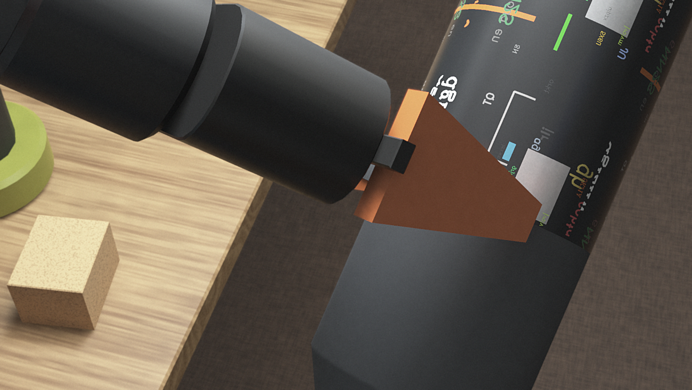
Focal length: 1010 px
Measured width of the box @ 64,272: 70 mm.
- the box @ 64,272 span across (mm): 70
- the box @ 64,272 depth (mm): 677
